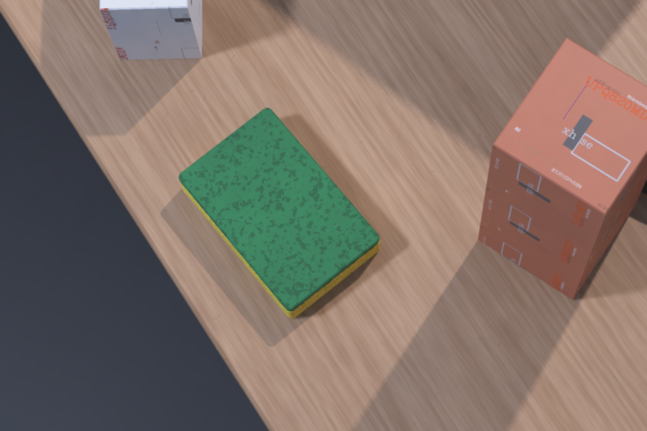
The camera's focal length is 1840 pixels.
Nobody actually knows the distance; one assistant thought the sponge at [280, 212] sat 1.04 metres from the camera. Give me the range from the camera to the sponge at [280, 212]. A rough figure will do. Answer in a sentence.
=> The sponge at [280, 212] has a depth from the camera of 1.14 metres.
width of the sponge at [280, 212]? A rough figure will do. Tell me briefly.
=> For the sponge at [280, 212], the width is 0.08 metres.
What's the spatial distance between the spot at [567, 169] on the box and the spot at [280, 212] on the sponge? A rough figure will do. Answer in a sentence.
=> Measured in 3D, the distance from the spot at [567, 169] on the box to the spot at [280, 212] on the sponge is 0.23 metres.
